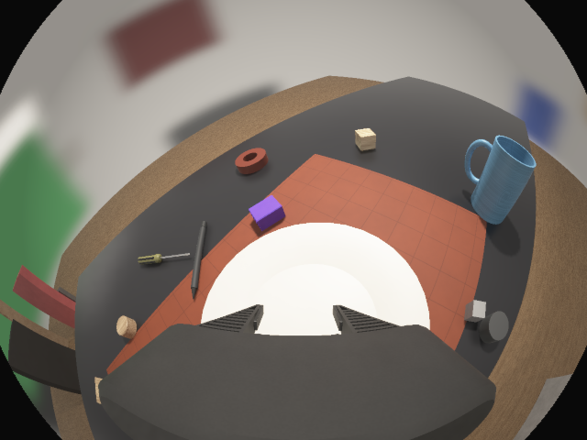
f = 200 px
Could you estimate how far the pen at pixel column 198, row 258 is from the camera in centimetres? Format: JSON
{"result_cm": 26.4}

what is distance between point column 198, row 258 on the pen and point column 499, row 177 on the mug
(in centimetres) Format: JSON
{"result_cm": 43.2}

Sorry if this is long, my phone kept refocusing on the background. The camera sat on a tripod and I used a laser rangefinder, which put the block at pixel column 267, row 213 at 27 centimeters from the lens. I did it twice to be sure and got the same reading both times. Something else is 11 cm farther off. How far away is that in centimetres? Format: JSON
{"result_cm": 38}

